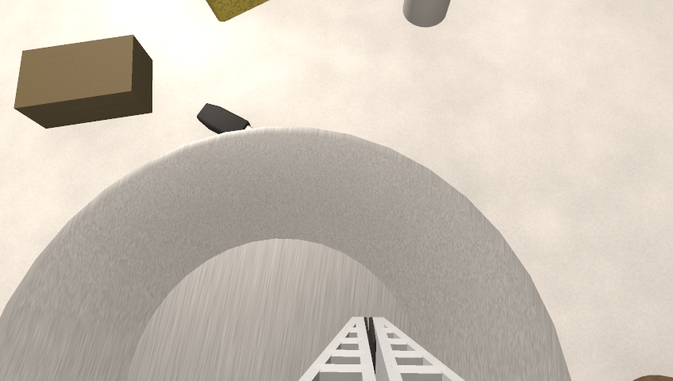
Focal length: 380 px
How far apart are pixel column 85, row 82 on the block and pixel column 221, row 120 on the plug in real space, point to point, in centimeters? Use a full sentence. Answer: A string stretched from pixel column 85, row 82 on the block to pixel column 221, row 120 on the plug would measure 5.7 centimeters.
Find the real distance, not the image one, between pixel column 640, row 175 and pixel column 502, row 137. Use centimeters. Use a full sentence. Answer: The distance from pixel column 640, row 175 to pixel column 502, row 137 is 5.5 centimeters.
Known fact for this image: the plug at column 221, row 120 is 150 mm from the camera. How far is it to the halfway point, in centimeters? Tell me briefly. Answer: Going by the figure you gave, it's 7.5 centimeters.
